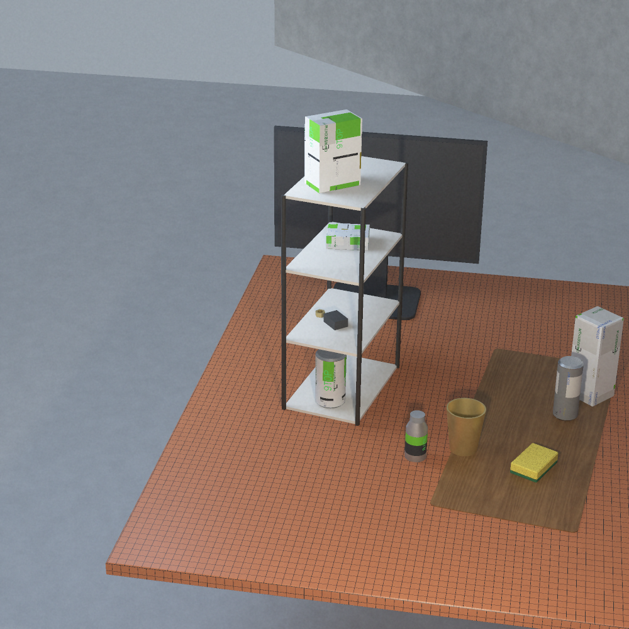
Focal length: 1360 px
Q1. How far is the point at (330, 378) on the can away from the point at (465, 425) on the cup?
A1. The direct distance between the point at (330, 378) on the can and the point at (465, 425) on the cup works out to 0.32 m.

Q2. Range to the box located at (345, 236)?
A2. Seen from the camera, the box located at (345, 236) lies at a depth of 2.87 m.

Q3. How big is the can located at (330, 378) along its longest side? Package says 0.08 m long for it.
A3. The overall length of the can located at (330, 378) works out to 0.08 m.

